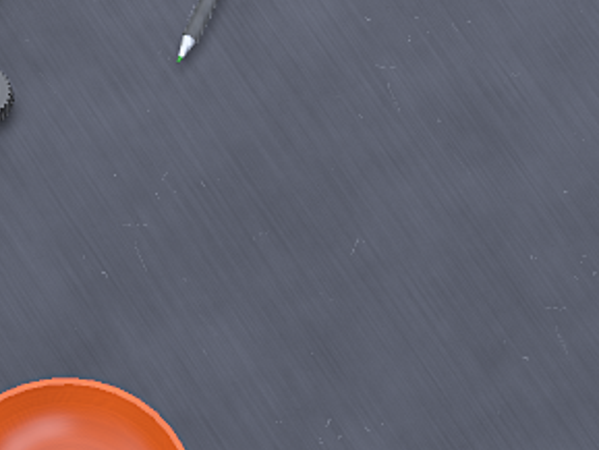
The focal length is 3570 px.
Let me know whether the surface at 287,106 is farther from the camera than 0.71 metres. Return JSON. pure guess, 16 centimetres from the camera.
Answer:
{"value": true}
